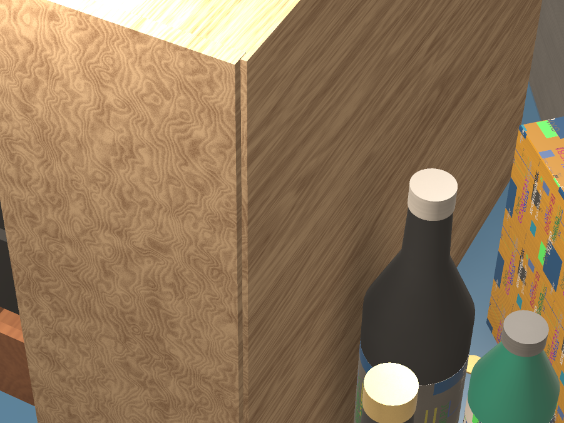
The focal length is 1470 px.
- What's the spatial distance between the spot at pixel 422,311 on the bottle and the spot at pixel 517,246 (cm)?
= 19.8
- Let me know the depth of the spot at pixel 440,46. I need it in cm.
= 99.4
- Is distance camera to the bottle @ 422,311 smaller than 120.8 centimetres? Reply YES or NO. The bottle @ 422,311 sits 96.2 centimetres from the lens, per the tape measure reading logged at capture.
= YES.
